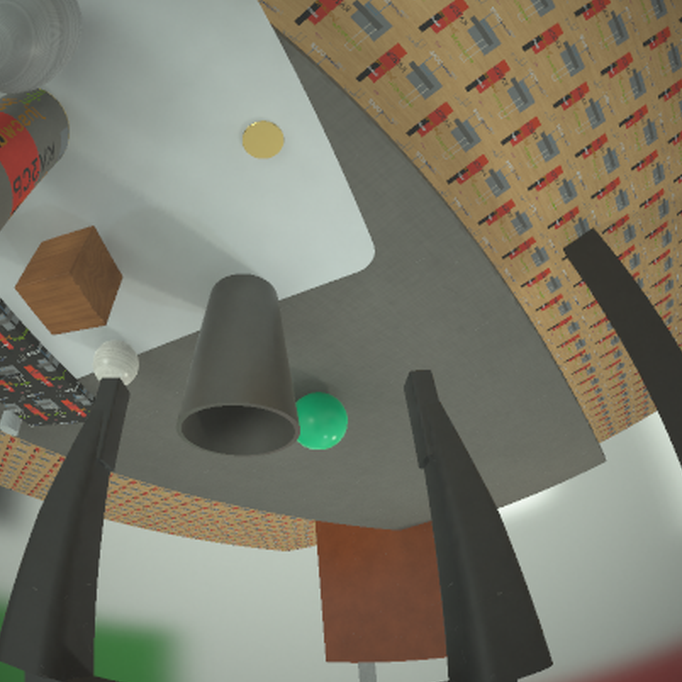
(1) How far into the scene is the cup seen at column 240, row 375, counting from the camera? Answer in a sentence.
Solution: I'd estimate 19.9 centimetres.
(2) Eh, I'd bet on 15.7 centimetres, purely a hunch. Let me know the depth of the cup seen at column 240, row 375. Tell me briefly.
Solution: 19.9 centimetres, roughly.
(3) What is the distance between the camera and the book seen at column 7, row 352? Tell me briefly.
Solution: Depth: 27.1 centimetres.
